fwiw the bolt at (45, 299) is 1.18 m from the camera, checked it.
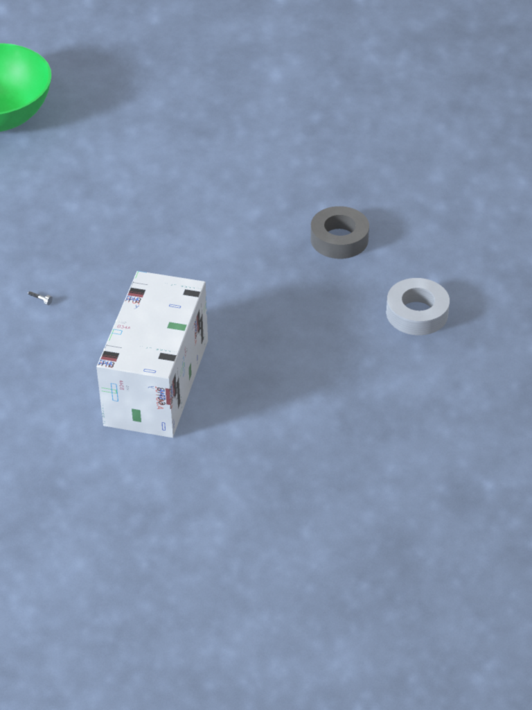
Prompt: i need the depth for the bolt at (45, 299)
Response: 1.18 m

